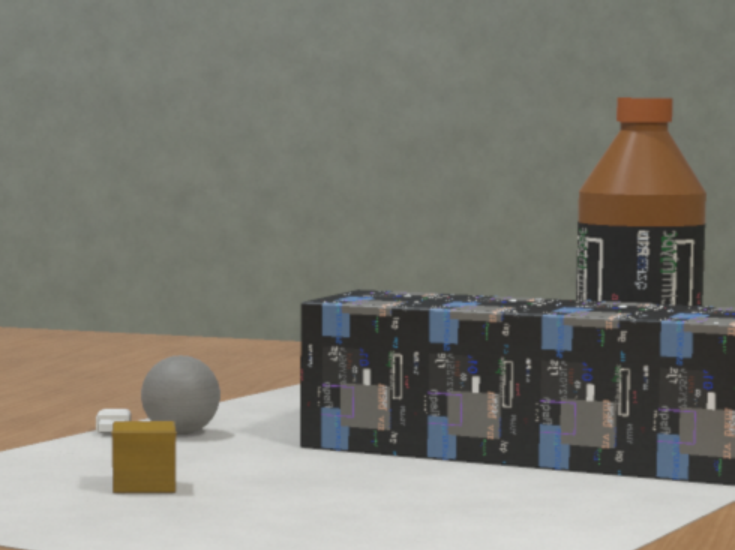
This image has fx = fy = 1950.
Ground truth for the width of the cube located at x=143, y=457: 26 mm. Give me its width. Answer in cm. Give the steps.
Real span ≈ 2.6 cm, as given
So the width is 2.6 cm.
